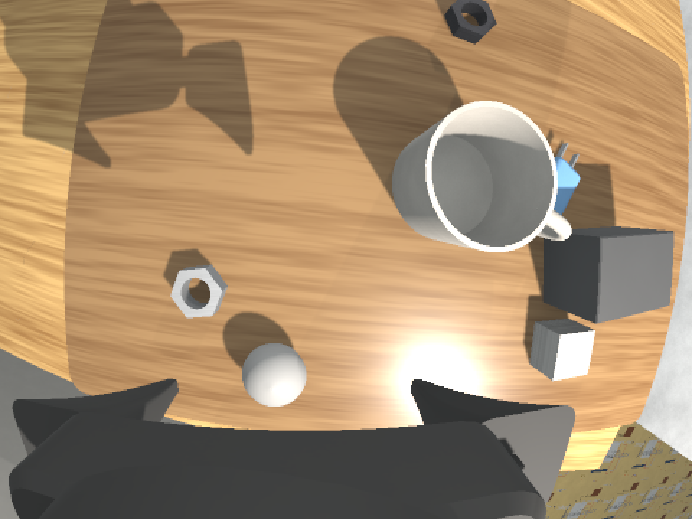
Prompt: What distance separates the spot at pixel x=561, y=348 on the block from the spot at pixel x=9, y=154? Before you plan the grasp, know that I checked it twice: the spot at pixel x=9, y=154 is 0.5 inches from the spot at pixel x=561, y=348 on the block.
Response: That 0.5 inches doesn't fit this picture. I'd estimate 18.4 inches.

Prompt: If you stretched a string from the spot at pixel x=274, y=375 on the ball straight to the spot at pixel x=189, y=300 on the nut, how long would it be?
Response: 3.1 inches

